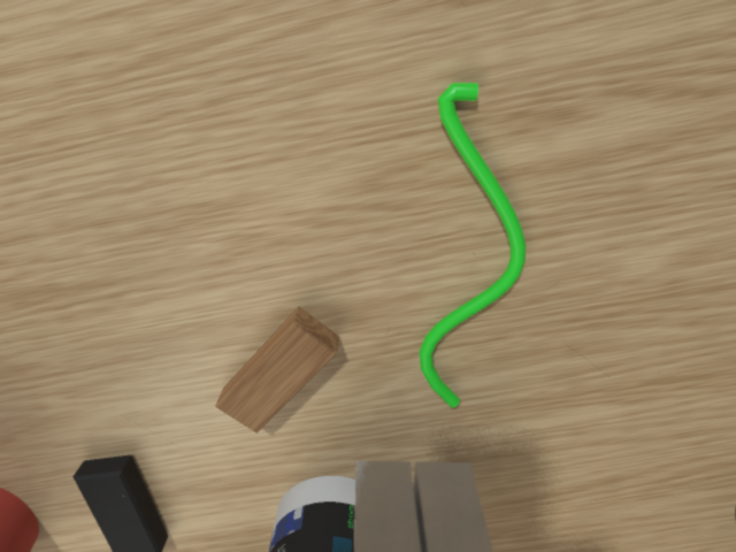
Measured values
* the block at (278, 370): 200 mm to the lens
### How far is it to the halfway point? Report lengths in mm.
100

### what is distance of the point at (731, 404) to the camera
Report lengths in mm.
224

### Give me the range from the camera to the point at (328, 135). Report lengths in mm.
176

